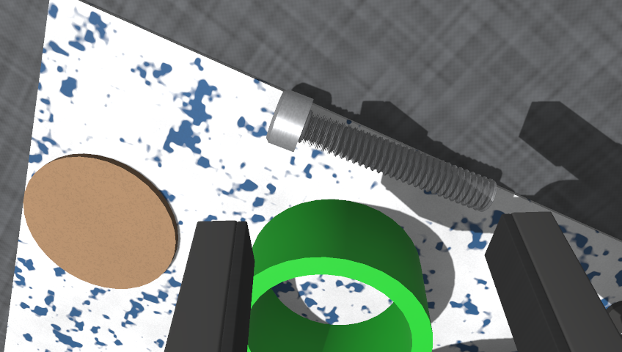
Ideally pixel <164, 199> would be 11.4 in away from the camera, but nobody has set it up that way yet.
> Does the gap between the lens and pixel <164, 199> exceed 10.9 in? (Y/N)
N.
